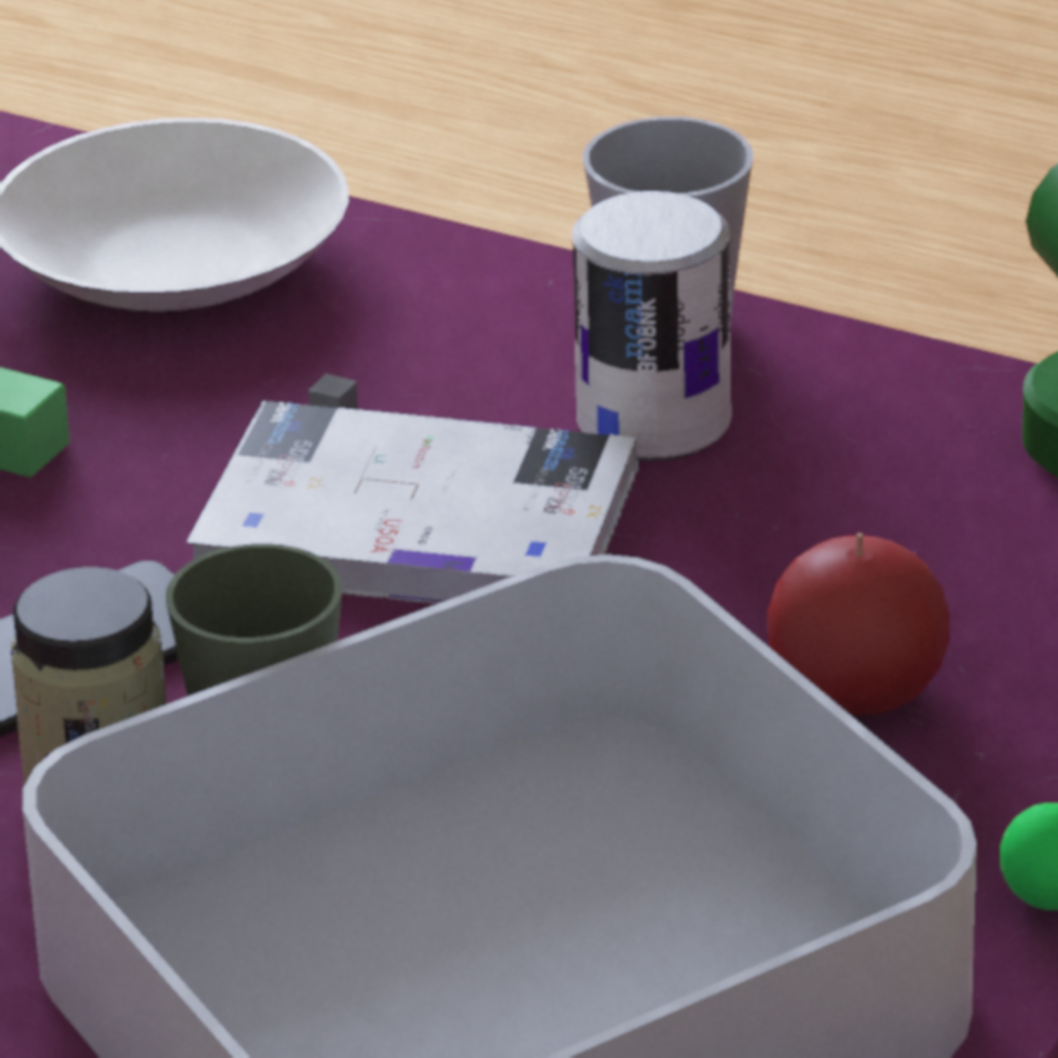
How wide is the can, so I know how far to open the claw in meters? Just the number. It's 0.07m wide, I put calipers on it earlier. 0.07
